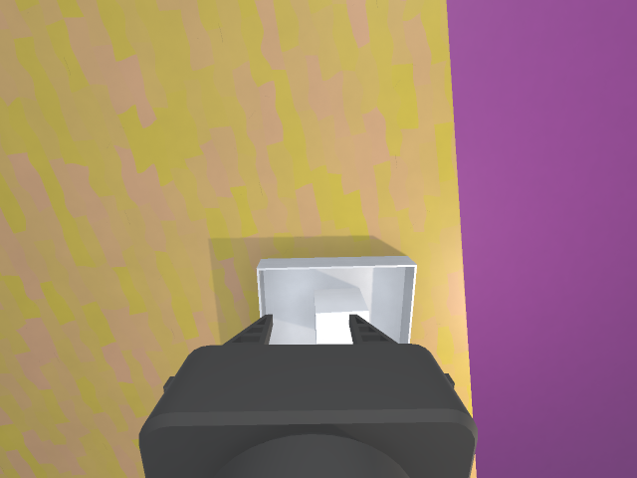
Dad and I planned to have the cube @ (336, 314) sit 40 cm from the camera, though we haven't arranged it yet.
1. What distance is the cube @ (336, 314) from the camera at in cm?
30.3
